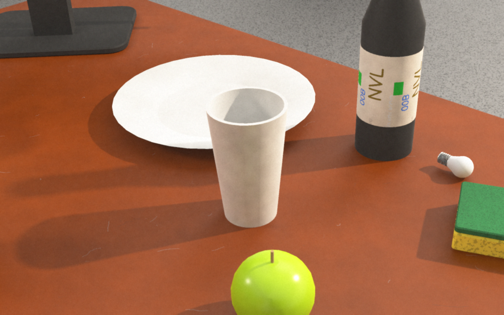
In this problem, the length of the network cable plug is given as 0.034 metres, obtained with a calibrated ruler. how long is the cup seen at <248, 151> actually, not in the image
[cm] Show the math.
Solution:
Depth ≈ 60.4 cm
Endpoints: (246, 86), (246, 227)
Size in the image = 227 - 86 = 141 px
Focal length ≈ 680 px
Physical size = depth * size in the image / focal length = 60.4 * 141 / 680 = 12.5 cm
